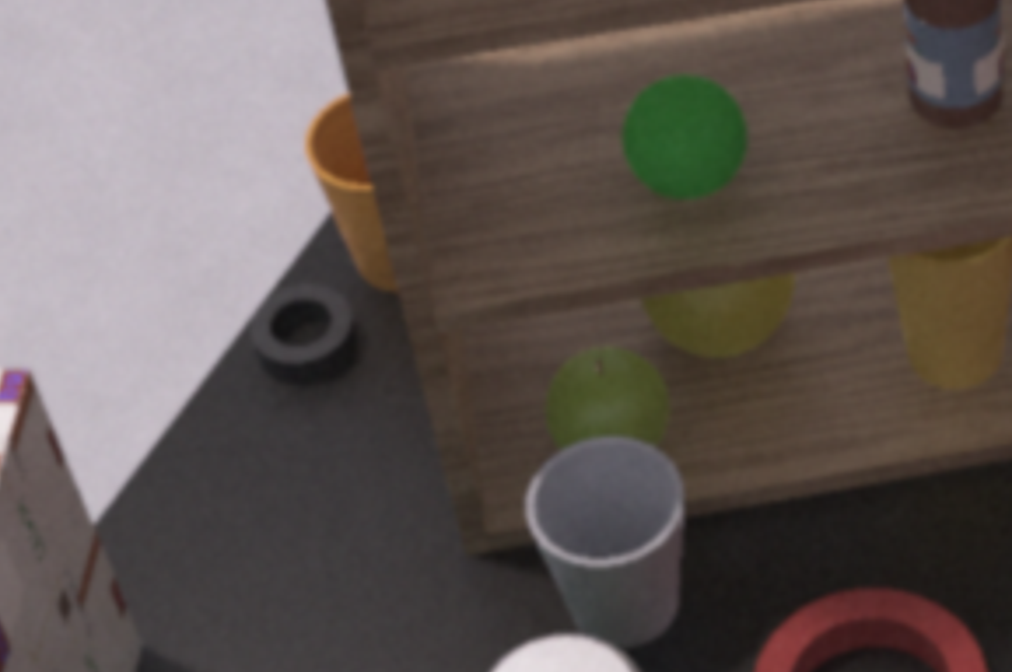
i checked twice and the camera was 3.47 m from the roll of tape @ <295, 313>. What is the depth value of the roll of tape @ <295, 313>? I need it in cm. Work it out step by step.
Depth: about 347.0 cm (as stated)
So the depth is 347.0 cm.
